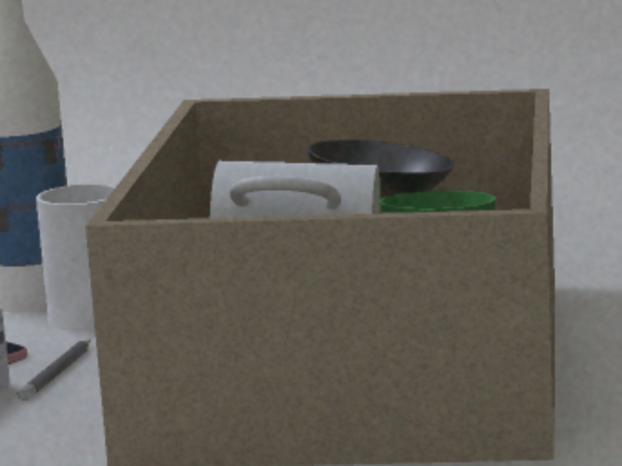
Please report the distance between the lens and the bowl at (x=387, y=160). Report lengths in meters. That's 1.75 meters.
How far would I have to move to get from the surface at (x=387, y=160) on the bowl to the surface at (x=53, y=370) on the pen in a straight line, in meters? That's roughly 0.3 meters.
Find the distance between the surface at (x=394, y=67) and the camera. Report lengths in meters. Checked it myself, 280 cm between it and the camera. The answer is 2.8 meters.
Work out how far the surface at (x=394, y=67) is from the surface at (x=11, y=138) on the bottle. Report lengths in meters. Straight line: 1.05 meters.
